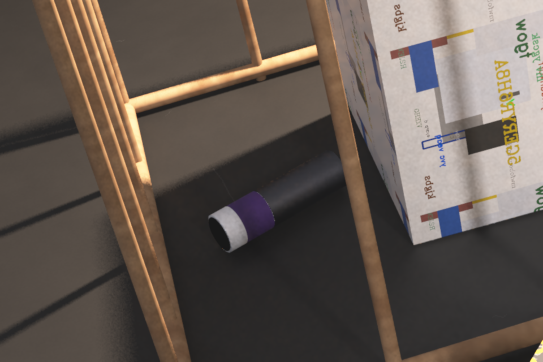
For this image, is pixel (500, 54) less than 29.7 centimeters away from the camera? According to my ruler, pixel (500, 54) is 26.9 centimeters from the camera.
Yep.
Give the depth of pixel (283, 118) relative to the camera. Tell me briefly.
That's 36 centimeters.
